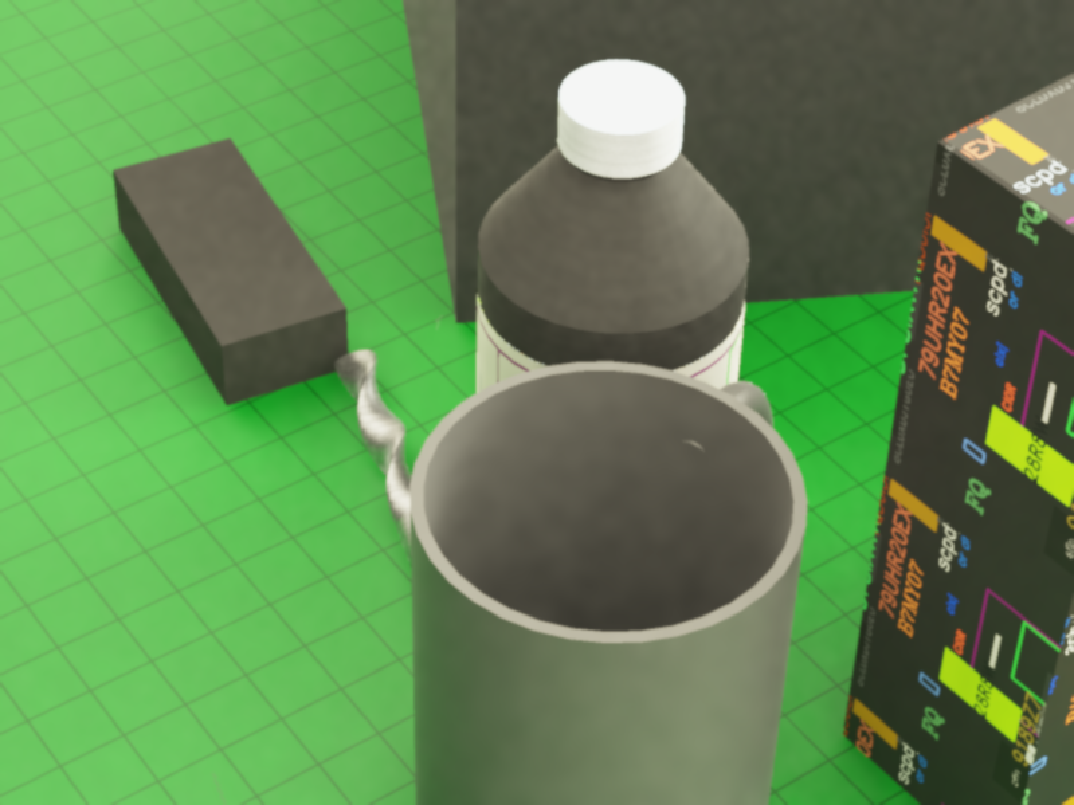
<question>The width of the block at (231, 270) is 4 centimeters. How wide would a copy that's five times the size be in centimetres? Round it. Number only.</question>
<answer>20</answer>
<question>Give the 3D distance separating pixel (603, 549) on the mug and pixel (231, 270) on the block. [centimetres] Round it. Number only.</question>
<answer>16</answer>
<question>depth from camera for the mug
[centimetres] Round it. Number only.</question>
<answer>58</answer>
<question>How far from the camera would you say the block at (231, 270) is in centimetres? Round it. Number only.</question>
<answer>68</answer>
